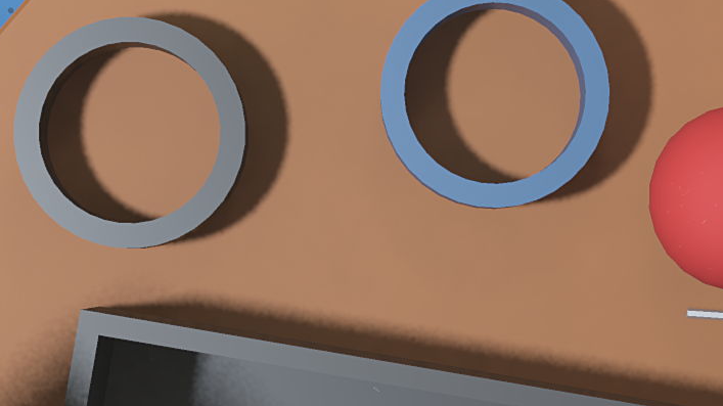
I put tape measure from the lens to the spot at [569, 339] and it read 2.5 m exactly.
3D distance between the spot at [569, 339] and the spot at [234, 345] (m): 0.25
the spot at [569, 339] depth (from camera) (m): 2.5
